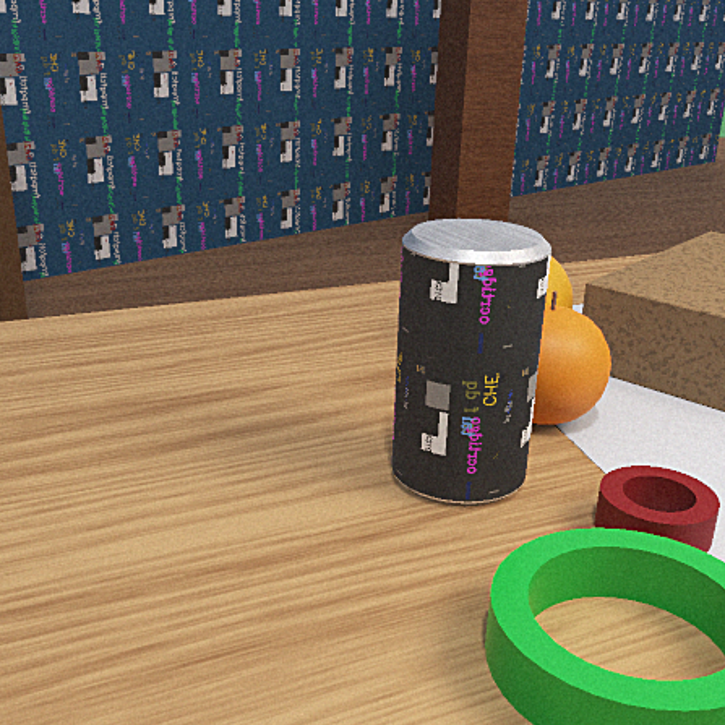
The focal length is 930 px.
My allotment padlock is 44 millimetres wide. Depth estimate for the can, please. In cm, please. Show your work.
Actual size ≈ 6.3 cm
Endpoints: (397, 355), (538, 369)
Size in the image = √((538 - 397)² + (369 - 355)²) = 142 px
Distance = focal length · actual size / size in the image = 930 · 6.3 / 142 = 41.3 cm
